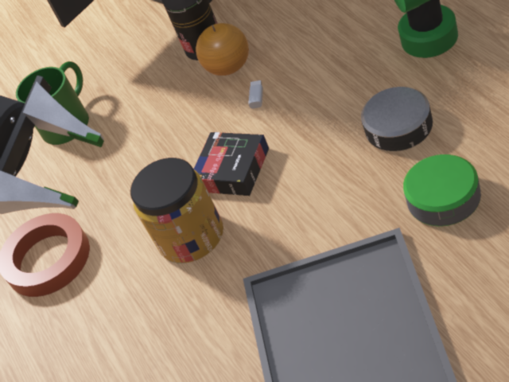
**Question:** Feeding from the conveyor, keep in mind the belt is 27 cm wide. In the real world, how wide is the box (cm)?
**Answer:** 8 cm.

